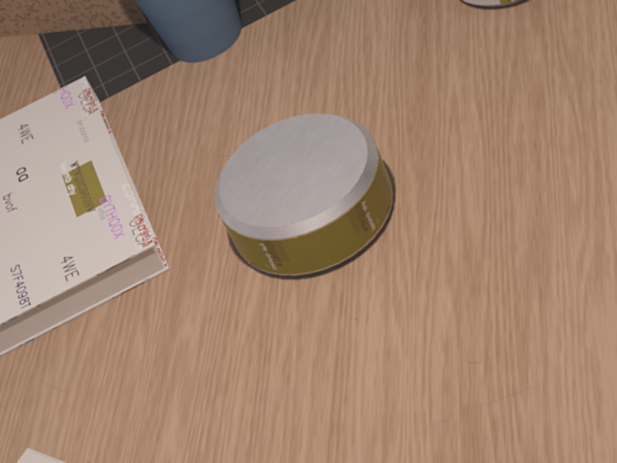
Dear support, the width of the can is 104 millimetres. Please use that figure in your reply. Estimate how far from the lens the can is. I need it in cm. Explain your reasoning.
Real size = 10.4 cm (given)
Opposite edges: (228, 232), (380, 156)
Size in the image = √((380 - 228)² + (232 - 156)²) = 170 px
Focal length ≈ 1310 px
Depth = focal length × real size / size in the image = 1310 × 10.4 / 170 = 80.1 cm
